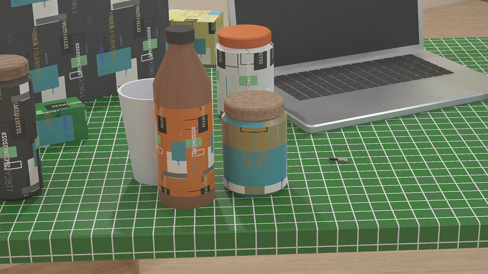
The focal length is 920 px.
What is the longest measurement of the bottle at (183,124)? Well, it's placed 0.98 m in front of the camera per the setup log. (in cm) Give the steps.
Distance from the camera = 98.0 cm (your figure)
Edges: (179, 24), (188, 209)
Apparent span = √((188 - 179)² + (209 - 24)²) = 185 px
Physical span = distance from the camera × apparent span / focal length = 98.0 × 185 / 920 = 19.7 cm
